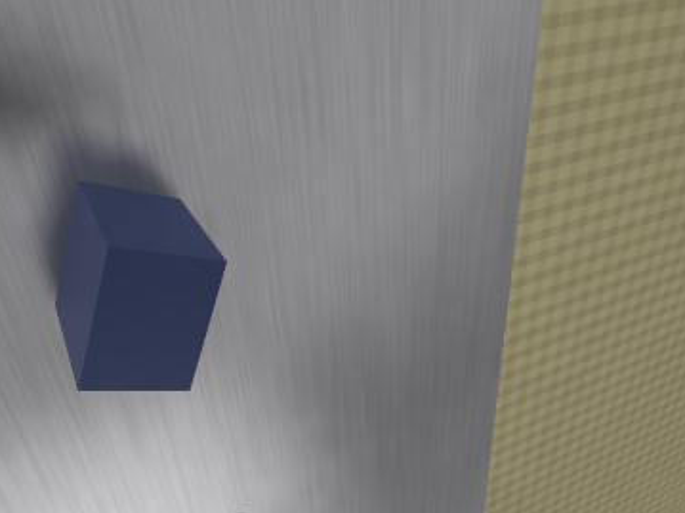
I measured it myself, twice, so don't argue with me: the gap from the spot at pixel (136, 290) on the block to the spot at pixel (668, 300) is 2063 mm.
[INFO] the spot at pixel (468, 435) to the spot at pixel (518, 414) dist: 1553 mm.
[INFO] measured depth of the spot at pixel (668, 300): 1950 mm.
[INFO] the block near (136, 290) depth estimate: 193 mm.
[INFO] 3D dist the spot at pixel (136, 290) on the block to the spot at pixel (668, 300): 2063 mm.
